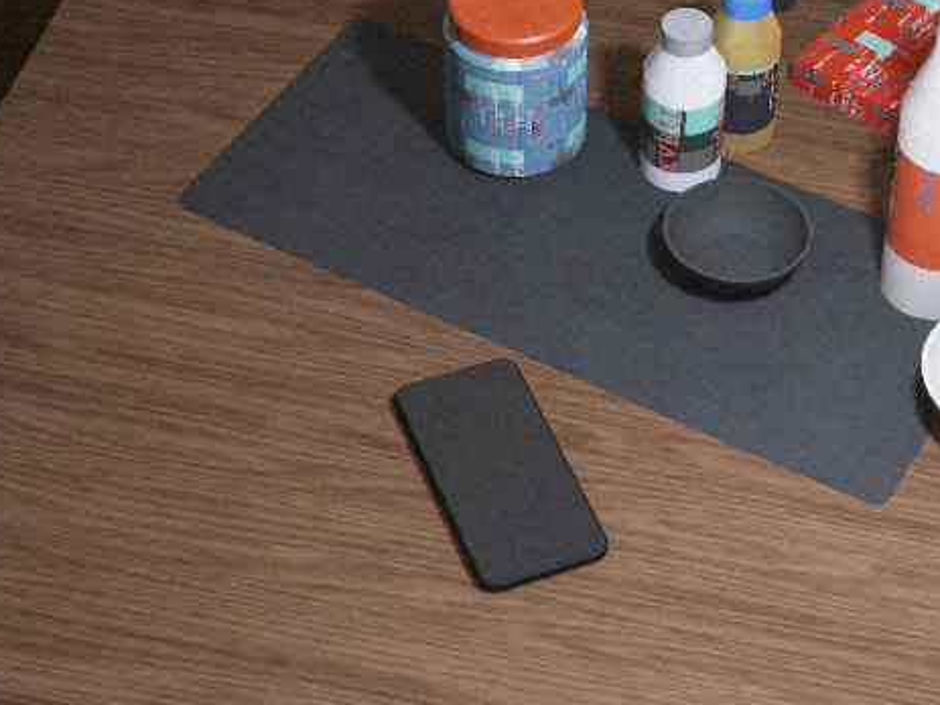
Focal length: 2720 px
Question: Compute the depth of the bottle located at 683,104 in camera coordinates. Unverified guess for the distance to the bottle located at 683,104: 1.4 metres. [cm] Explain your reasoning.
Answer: Real span ≈ 4.8 cm
Endpoints: (642, 97), (723, 102)
Span in the image = sqrt((723 - 642)^2 + (102 - 97)^2) = 81 px
Depth = focal length * real span / span in the image = 2720 * 4.8 / 81 = 161.2 cm
